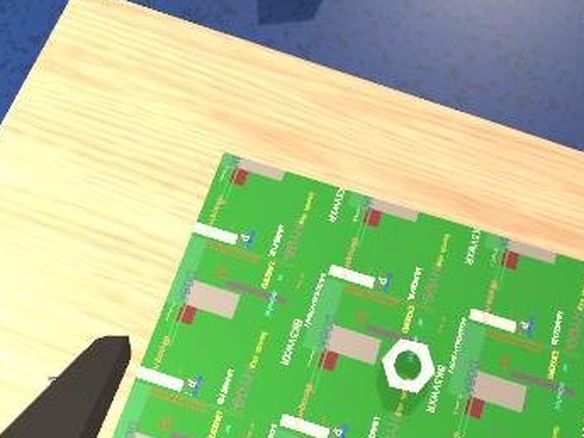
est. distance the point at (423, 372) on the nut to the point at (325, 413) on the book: 1.8 inches
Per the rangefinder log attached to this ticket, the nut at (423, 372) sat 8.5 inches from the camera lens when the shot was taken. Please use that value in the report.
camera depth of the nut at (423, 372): 8.5 inches
